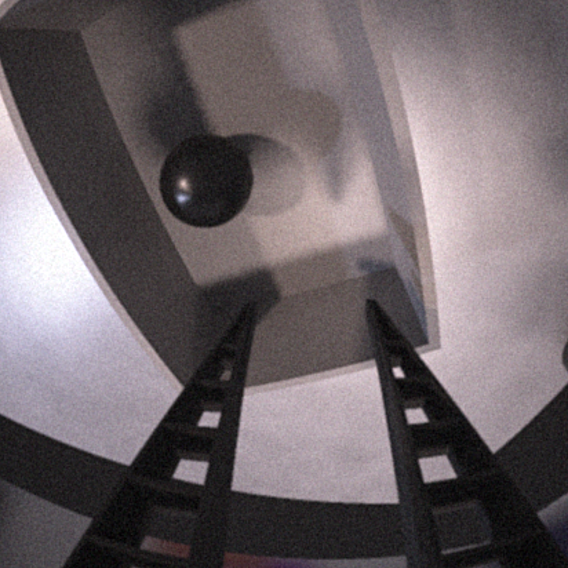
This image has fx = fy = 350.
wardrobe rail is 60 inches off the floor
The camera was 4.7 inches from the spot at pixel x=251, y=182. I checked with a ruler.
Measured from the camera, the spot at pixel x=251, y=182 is 4.7 inches away.
